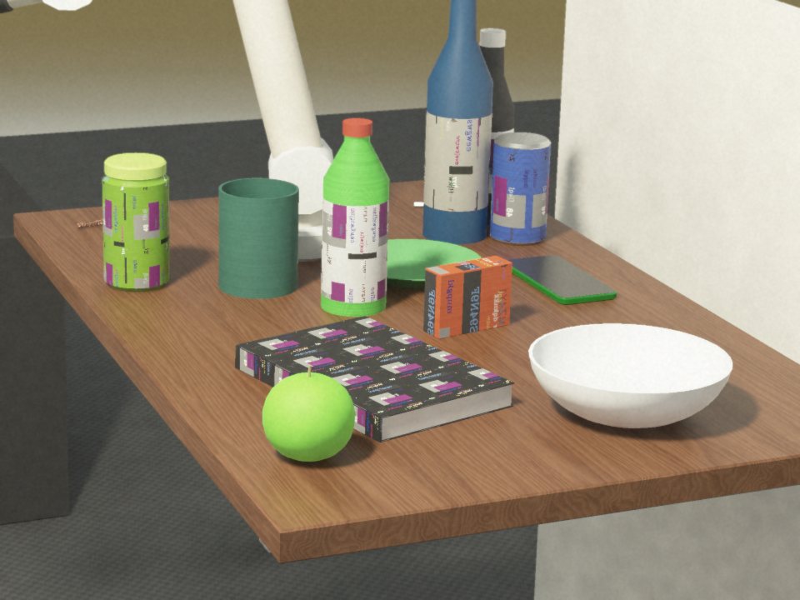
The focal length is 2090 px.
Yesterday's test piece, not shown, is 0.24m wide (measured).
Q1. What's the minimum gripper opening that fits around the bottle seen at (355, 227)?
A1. 0.07m

